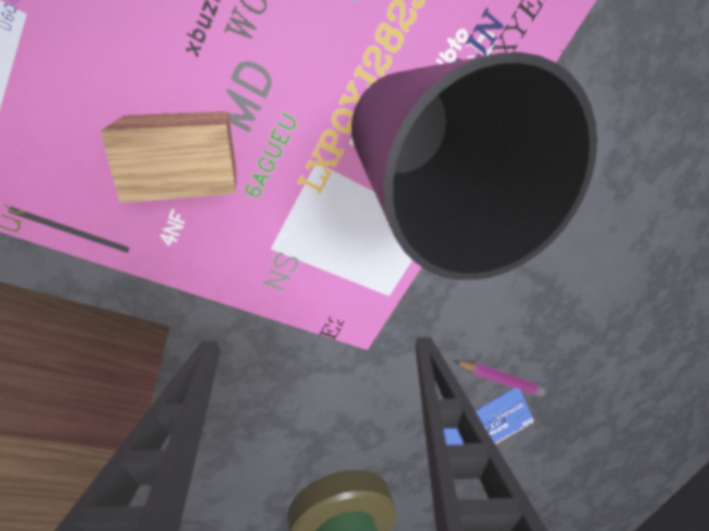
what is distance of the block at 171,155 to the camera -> 0.174m
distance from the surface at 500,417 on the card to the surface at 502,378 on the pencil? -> 0.058m
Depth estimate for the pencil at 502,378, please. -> 0.332m
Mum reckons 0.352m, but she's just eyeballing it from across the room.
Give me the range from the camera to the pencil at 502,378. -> 0.332m
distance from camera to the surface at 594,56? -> 0.237m
